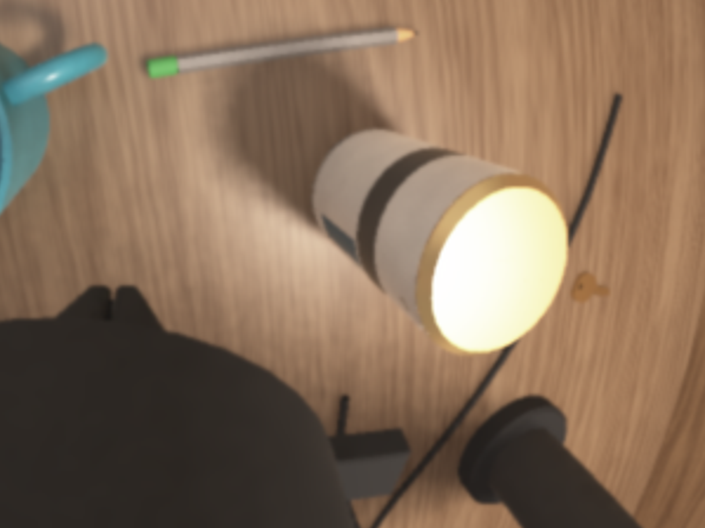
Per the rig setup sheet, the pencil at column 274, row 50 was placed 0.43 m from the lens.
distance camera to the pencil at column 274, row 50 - 0.43 m
